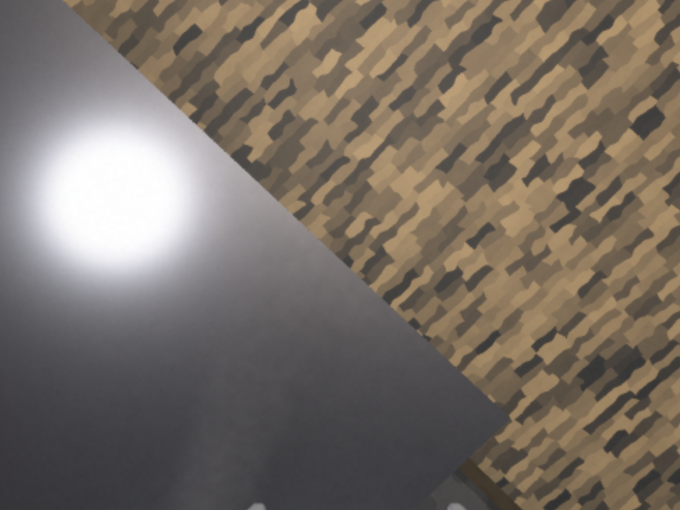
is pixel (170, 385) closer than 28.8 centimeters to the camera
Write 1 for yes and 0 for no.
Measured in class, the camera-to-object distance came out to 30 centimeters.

0

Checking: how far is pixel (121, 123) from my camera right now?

28.4 centimeters

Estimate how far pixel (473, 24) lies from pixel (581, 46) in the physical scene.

16.3 centimeters

